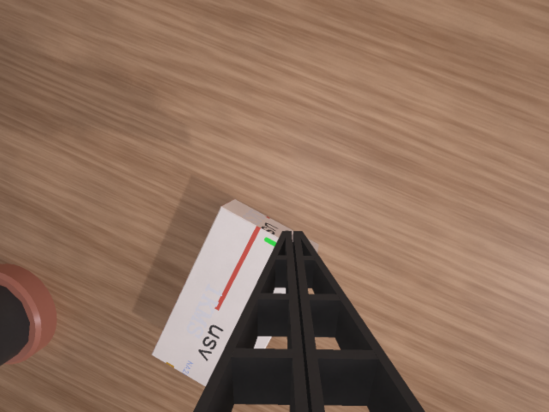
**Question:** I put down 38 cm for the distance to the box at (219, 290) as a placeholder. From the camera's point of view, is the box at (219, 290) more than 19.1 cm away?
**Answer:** Yes

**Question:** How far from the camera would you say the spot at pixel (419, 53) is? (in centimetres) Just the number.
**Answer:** 22.5

